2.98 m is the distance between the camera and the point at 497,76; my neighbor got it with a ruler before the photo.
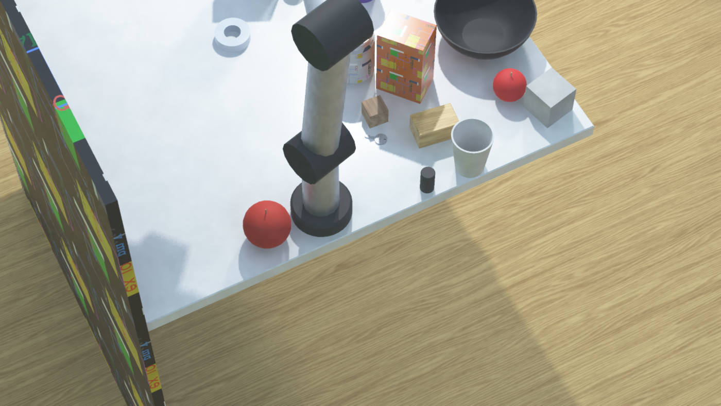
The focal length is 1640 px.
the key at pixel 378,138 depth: 2.96 m
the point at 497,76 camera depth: 2.98 m
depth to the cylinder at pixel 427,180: 2.86 m
